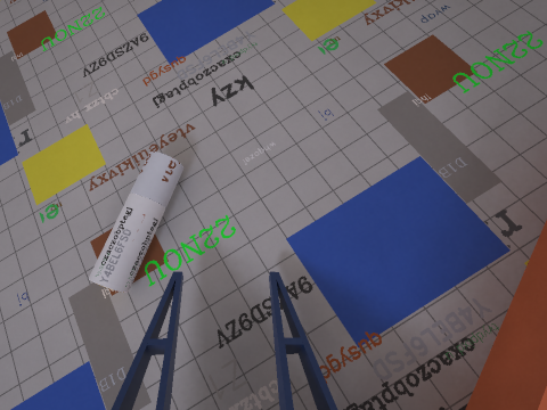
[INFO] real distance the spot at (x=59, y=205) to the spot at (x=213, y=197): 8.5 cm
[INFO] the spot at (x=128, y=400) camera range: 9.3 cm
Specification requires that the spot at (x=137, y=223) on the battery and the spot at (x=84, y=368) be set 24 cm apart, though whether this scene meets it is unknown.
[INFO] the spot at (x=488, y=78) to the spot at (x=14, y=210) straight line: 25.6 cm
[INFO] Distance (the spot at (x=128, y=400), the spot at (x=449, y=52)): 21 cm
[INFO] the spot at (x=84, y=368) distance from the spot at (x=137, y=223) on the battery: 6.9 cm
